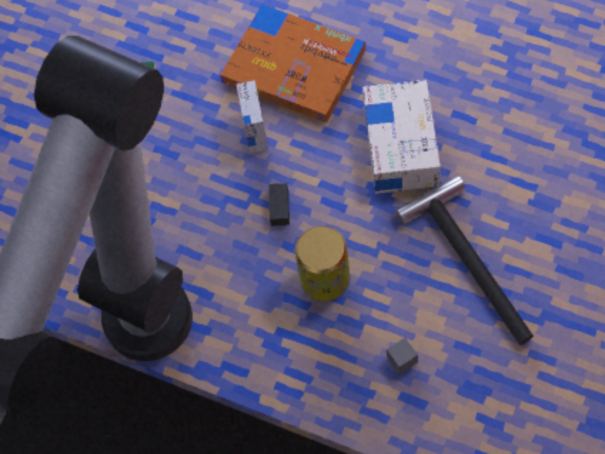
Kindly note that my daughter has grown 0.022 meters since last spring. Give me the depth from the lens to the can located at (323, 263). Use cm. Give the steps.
Actual span ≈ 7.0 cm
Opposite edges: (298, 265), (347, 260)
Apparent span = √((347 − 298)² + (265 − 260)²) = 49 px
Focal length ≈ 1240 px
Depth = focal length × actual span / apparent span = 1240 × 7.0 / 49 = 177.1 cm
